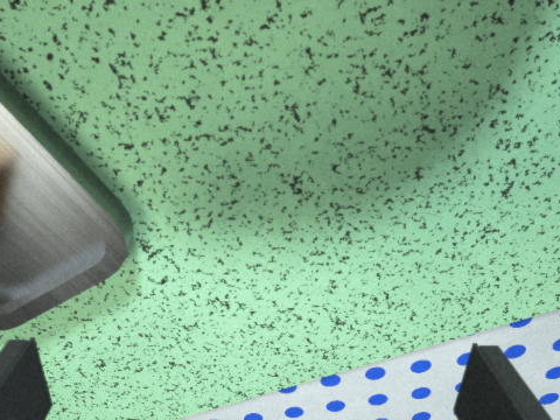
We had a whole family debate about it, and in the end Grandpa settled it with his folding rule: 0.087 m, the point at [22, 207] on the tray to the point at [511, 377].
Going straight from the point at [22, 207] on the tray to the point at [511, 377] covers 0.087 m.
